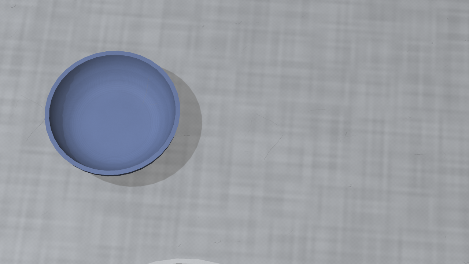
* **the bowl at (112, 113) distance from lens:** 74cm
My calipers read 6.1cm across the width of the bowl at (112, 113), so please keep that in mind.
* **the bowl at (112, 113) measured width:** 6.1cm
